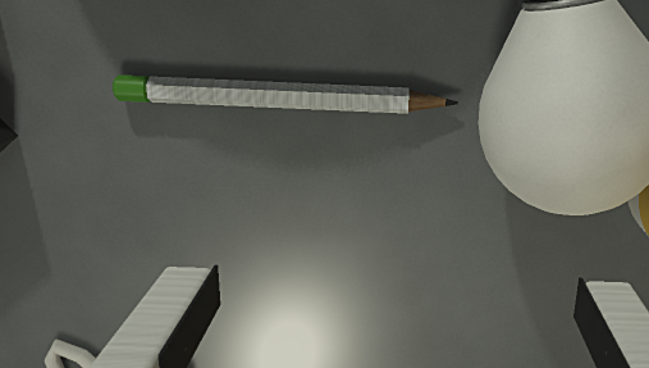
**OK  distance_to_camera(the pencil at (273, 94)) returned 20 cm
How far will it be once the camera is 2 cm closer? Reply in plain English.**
Going by the figure you gave, it's 18 cm.

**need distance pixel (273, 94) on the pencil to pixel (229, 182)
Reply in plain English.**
In the real scene, pixel (273, 94) on the pencil and pixel (229, 182) are separated by 3.4 cm, point to point.

